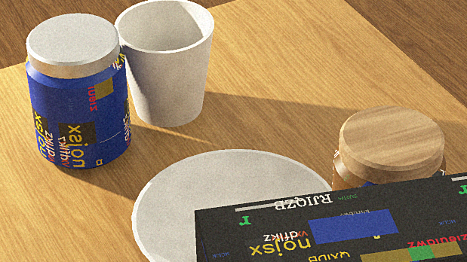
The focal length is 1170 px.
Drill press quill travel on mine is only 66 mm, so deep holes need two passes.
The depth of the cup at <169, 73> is 879 mm.
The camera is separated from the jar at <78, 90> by 832 mm.
